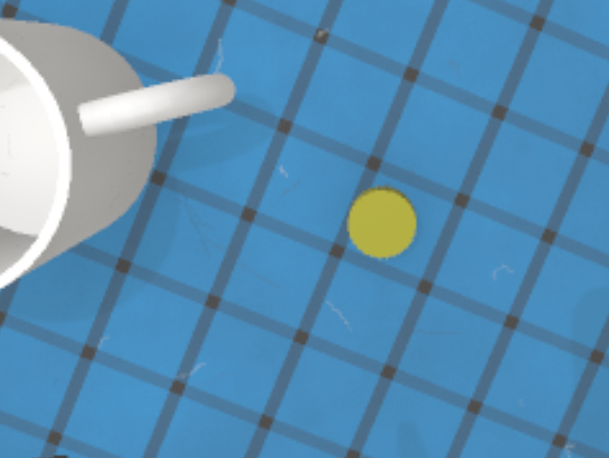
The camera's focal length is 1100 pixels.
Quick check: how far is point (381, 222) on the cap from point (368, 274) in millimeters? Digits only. 25
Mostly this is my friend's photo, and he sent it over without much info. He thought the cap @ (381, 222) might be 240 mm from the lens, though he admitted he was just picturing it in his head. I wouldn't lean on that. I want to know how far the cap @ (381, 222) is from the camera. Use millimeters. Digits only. 374
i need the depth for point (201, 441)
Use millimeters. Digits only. 404
